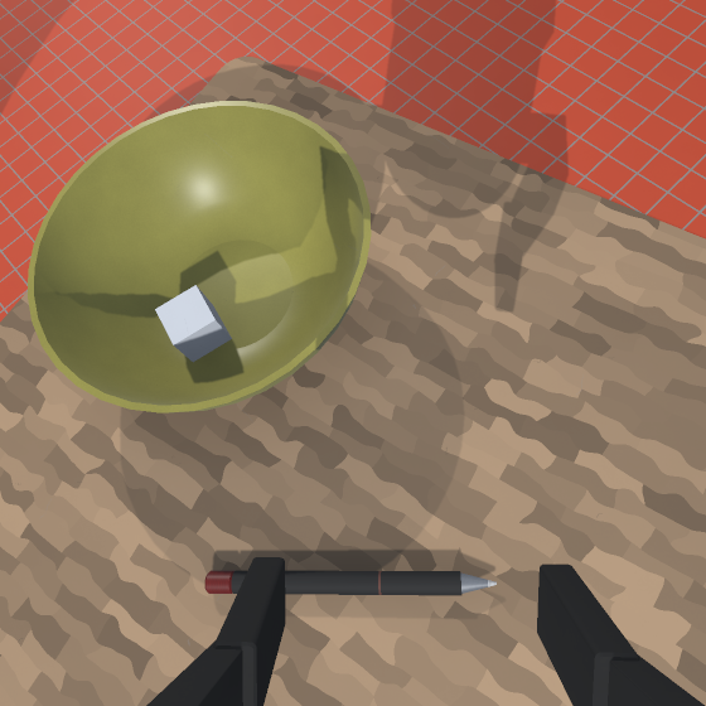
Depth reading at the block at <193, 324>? The depth at the block at <193, 324> is 0.269 meters.
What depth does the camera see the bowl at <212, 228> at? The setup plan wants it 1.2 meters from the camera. The bowl at <212, 228> sits 0.315 meters from the camera.
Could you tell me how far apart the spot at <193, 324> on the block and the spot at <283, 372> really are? The vector from the spot at <193, 324> on the block to the spot at <283, 372> has a length of 0.067 meters.
